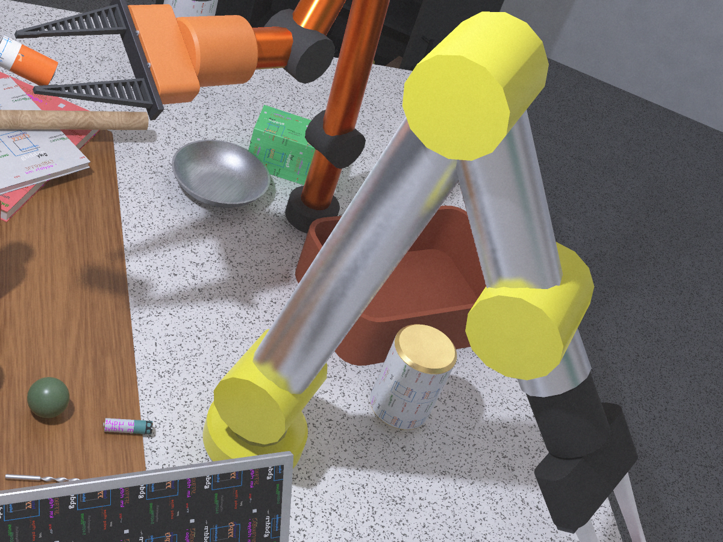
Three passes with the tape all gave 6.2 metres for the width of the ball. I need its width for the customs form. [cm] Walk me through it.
6.2 metres can't be right, so I'll go by the picture.
Depth ≈ 109.4 cm
Endpoints: (27, 397), (68, 397)
Size in the image = 68 − 27 = 41 px
Focal length ≈ 1060 px
Actual size = depth × size in the image / focal length = 109.4 × 41 / 1060 = 4.2 cm
